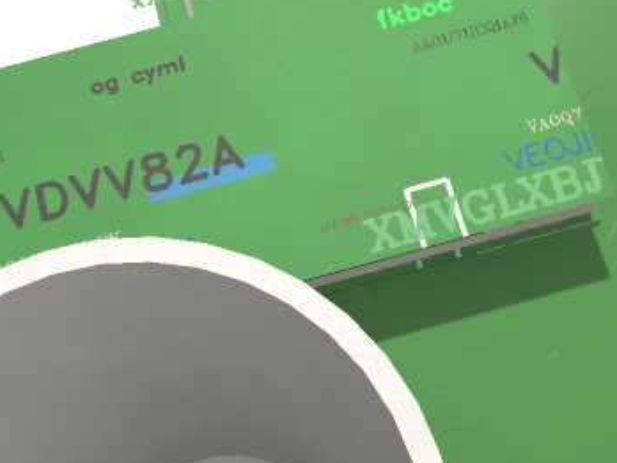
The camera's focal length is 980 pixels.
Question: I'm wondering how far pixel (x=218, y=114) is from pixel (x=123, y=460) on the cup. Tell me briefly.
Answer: Straight-line distance, pixel (x=123, y=460) on the cup to pixel (x=218, y=114): 7.5 cm.

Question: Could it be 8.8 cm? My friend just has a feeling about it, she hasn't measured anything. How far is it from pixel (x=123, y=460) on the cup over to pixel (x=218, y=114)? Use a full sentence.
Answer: The straight-line distance between pixel (x=123, y=460) on the cup and pixel (x=218, y=114) is 7.5 cm.

